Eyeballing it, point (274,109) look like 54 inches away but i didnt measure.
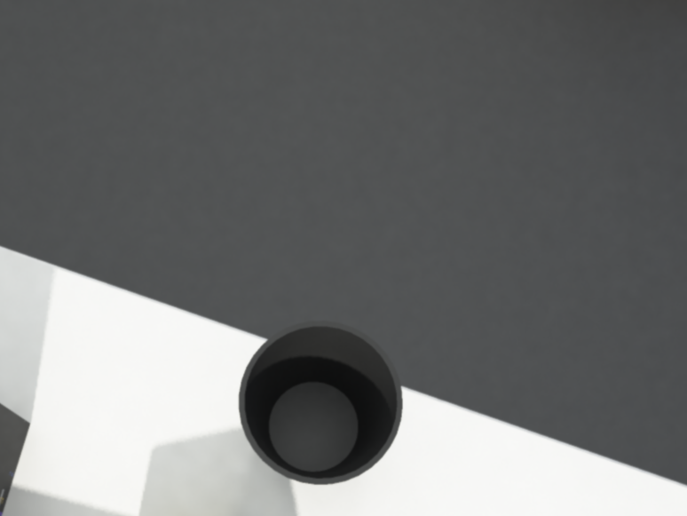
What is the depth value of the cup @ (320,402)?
19.9 inches.

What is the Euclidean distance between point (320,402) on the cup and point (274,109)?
36.5 inches.

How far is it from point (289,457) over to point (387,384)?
3.4 inches.

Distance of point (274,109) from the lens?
53.9 inches.

